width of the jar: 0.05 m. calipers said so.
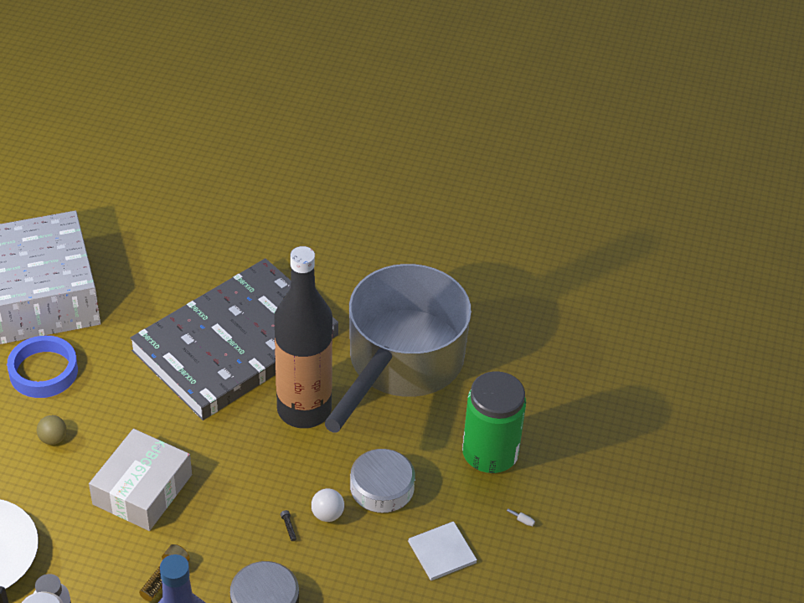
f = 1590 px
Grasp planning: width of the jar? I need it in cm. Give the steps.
True size ≈ 5.0 cm, as given
So the width is 5.0 cm.
